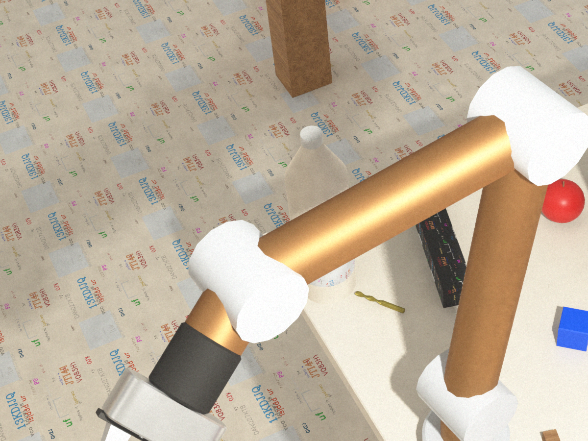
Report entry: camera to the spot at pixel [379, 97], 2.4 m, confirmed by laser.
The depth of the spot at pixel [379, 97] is 2.4 m.
